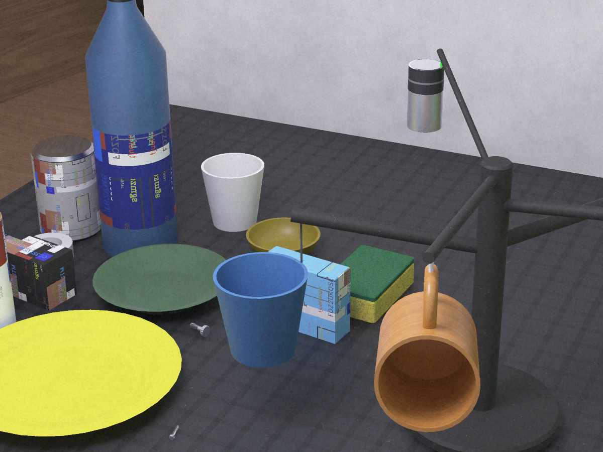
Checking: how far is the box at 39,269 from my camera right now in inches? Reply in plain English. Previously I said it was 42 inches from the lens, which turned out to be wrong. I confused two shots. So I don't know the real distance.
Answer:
Somewhere near 50 inches.
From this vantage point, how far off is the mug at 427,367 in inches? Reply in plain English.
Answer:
I'd estimate 37 inches.
